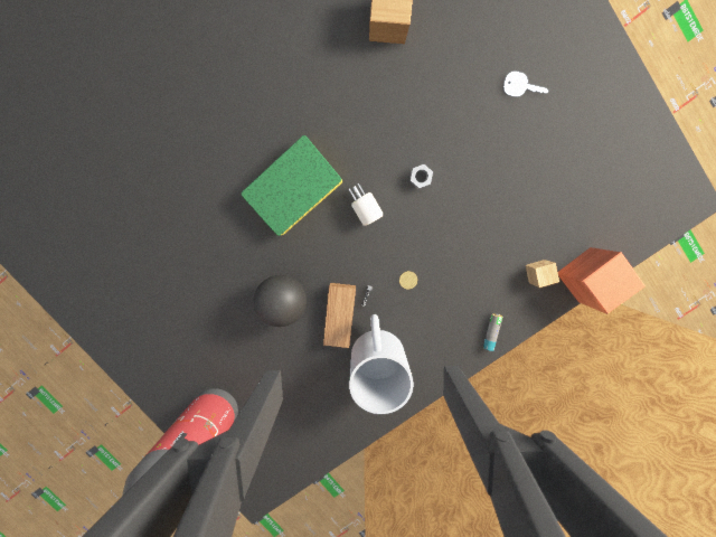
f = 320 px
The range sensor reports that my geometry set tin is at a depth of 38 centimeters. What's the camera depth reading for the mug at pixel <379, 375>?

It's roughly 46.7 centimeters from the lens.

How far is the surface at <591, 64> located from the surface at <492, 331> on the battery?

I get 35.5 centimeters.

